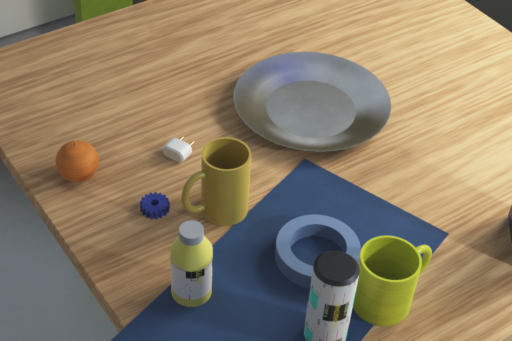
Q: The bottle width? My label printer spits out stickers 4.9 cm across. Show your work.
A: Distance ≈ 111.3 cm
Opposite edges: (170, 263), (211, 263)
Apparent size = 211 − 170 = 41 px
Focal length ≈ 910 px
Real size = distance × apparent size ÷ focal length = 111.3 × 41 ÷ 910 = 5.0 cm
